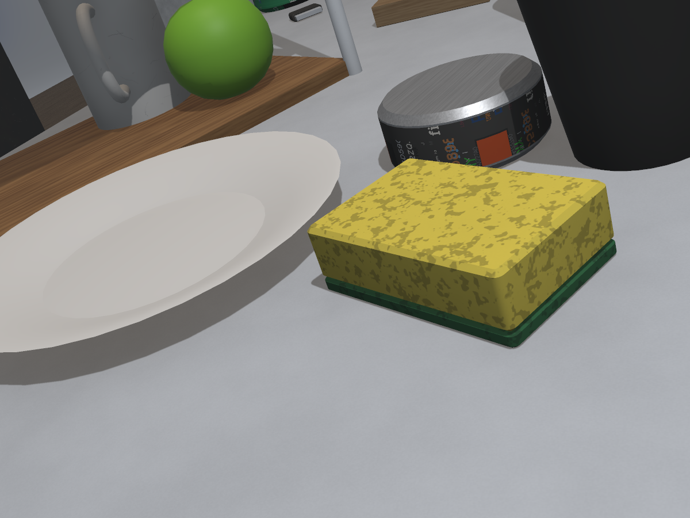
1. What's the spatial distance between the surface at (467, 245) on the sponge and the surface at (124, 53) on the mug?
Roughly 42.4 cm.
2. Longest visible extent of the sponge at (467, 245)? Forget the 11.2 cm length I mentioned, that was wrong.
close to 11.1 cm
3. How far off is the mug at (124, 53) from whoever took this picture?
It's about 61 cm away.
